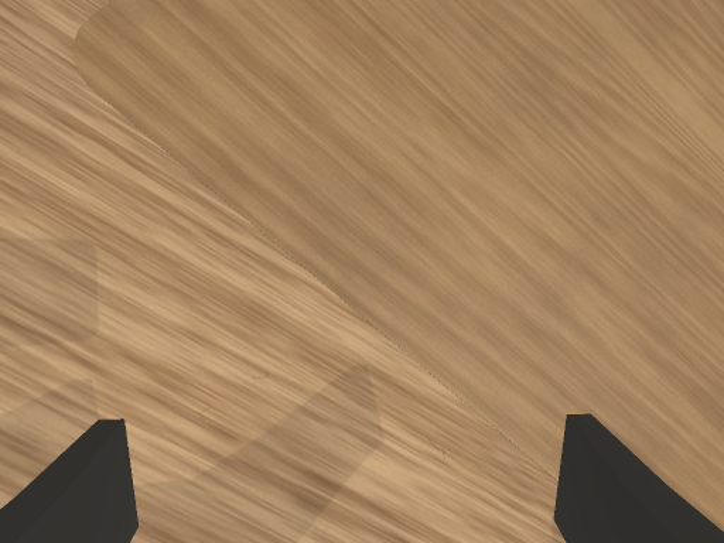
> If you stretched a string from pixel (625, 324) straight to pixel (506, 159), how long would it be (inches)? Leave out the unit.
3.1
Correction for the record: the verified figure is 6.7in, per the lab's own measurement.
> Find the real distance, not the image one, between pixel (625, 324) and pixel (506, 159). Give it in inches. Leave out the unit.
6.7
